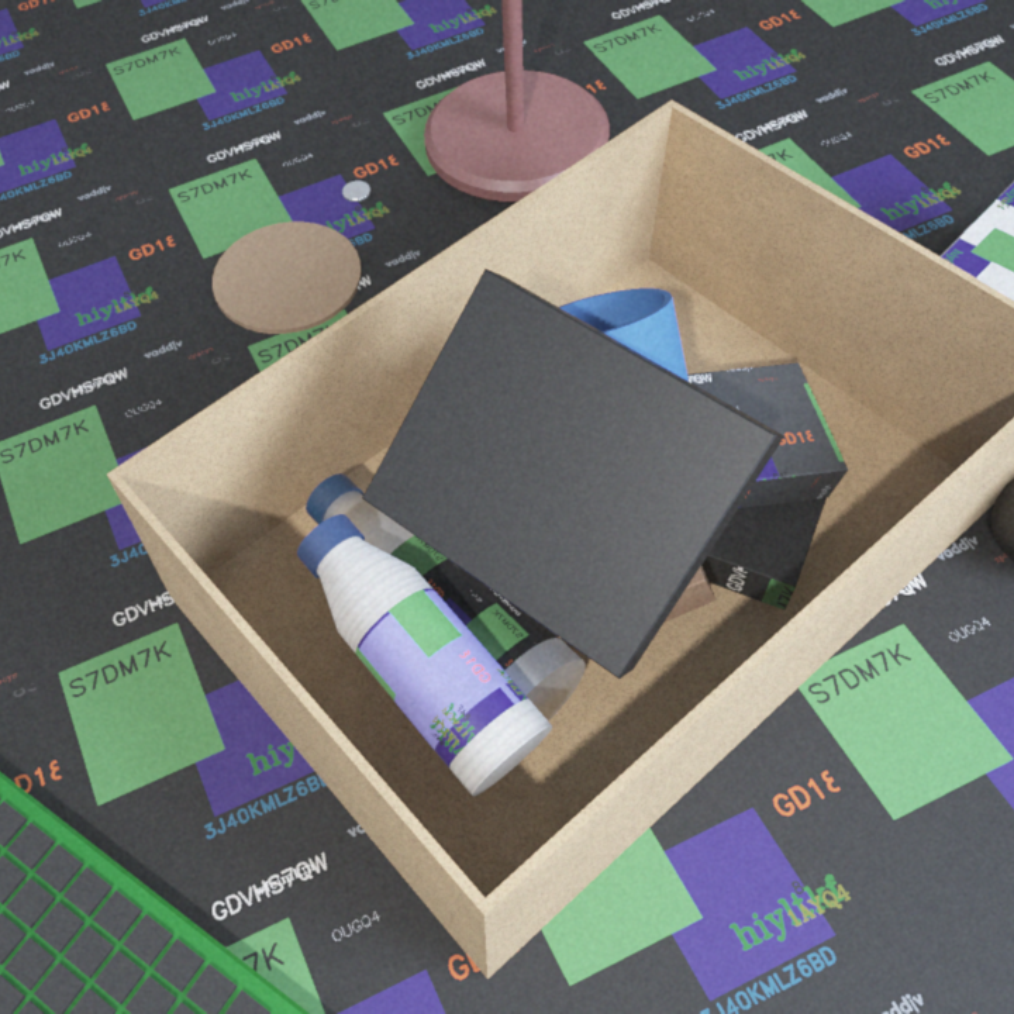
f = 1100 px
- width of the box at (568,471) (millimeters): 142
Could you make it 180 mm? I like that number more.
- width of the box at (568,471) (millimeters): 142
